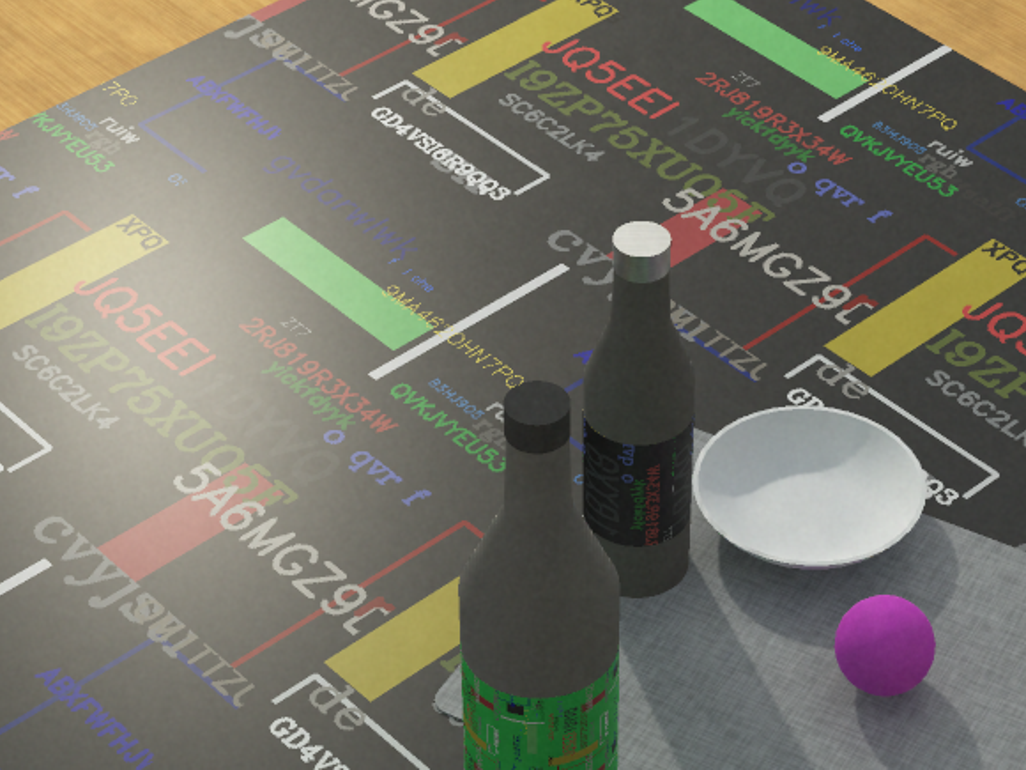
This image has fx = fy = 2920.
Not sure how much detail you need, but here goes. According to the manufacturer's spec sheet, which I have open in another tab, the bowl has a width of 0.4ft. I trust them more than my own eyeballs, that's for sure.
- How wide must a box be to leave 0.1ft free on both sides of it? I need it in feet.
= 0.6
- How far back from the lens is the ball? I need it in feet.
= 4.7
